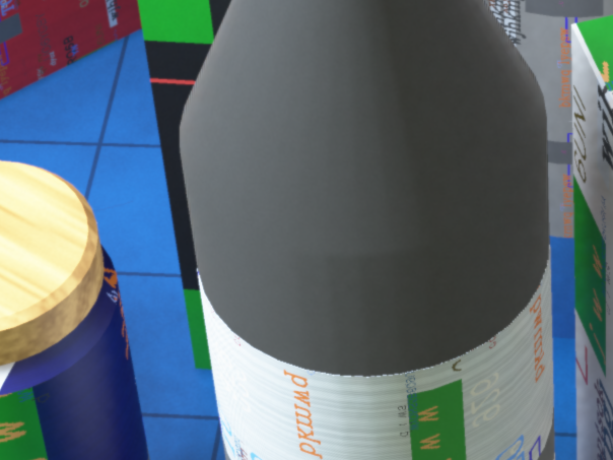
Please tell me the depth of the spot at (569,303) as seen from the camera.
79.2 cm from the camera.
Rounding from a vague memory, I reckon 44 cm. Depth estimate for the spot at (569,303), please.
The camera is 79.2 cm from the spot at (569,303).
